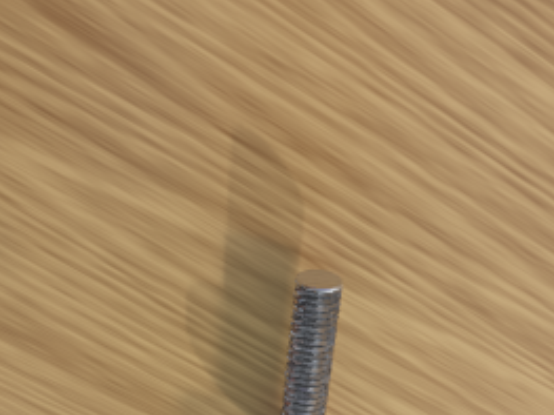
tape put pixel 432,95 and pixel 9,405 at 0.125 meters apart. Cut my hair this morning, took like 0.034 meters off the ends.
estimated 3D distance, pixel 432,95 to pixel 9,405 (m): 0.125
